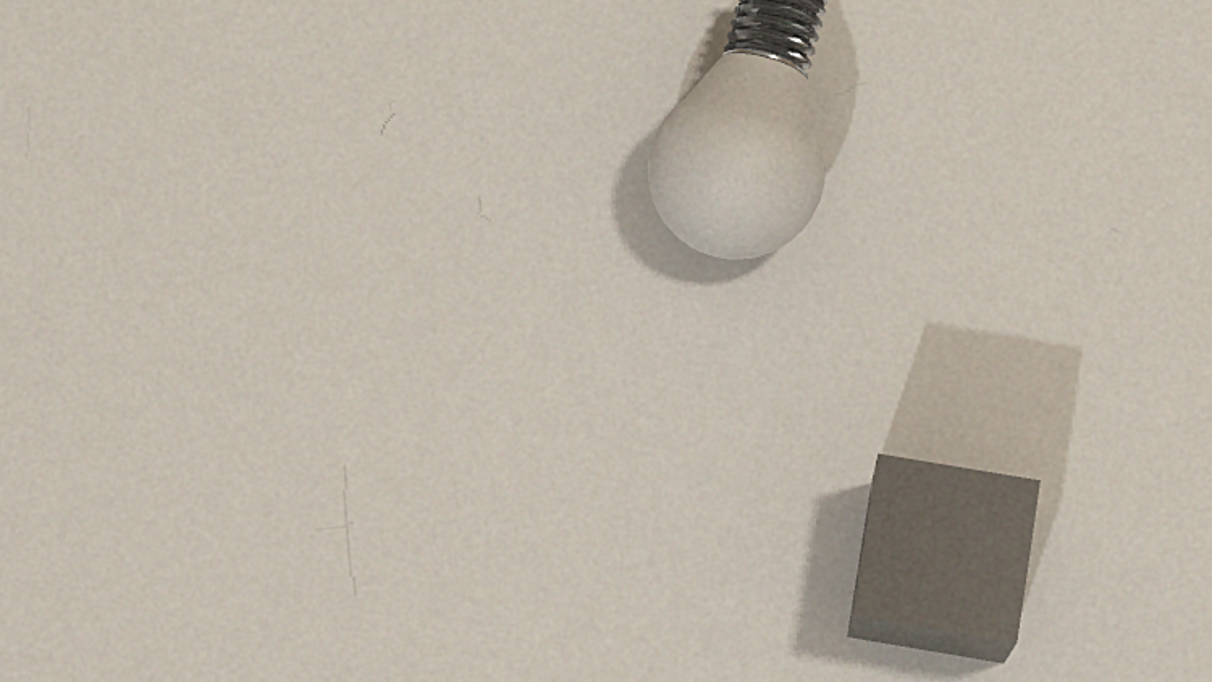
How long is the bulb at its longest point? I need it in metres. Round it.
About 0.05 meters.

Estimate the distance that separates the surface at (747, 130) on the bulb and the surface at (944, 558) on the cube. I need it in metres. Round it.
About 0.08 meters.

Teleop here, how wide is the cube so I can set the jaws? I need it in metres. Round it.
About 0.03 meters.

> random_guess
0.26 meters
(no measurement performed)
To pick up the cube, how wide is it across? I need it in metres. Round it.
About 0.03 meters.

